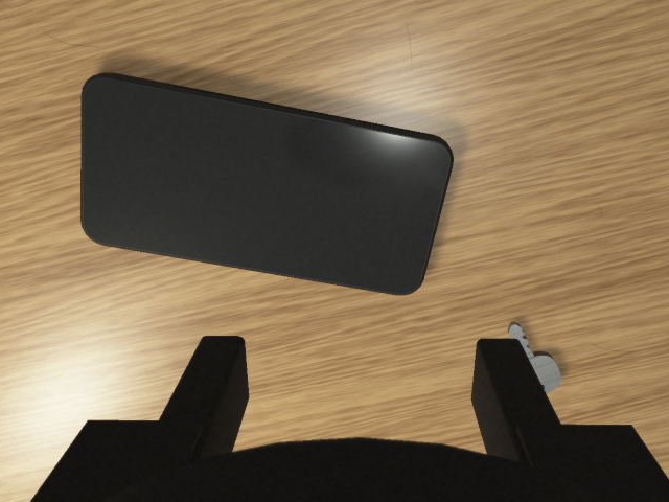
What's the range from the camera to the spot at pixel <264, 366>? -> About 276 mm.
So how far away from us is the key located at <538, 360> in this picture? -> About 264 mm.
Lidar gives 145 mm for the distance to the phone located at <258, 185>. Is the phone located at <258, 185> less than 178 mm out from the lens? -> Yes.
